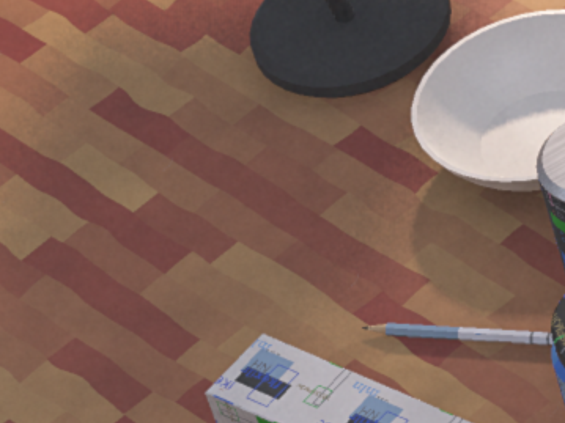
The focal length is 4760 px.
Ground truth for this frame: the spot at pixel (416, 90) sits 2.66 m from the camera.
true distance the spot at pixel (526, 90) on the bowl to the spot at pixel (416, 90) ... 0.07 m
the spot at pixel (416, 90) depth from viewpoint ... 2.66 m
